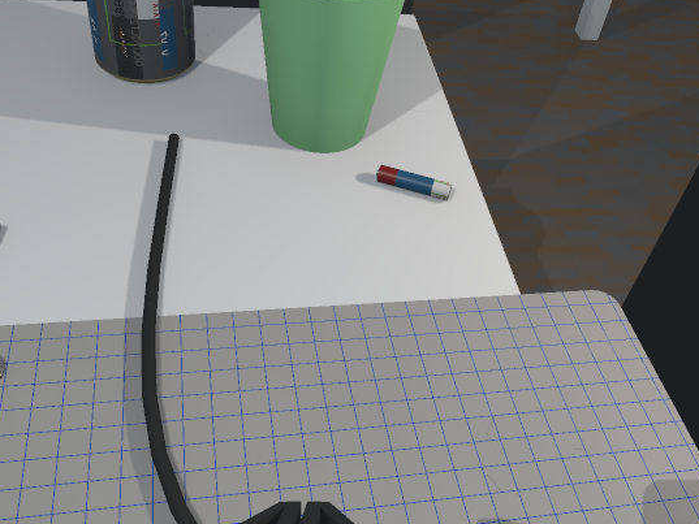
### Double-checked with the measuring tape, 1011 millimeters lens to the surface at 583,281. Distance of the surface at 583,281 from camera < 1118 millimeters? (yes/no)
Yes

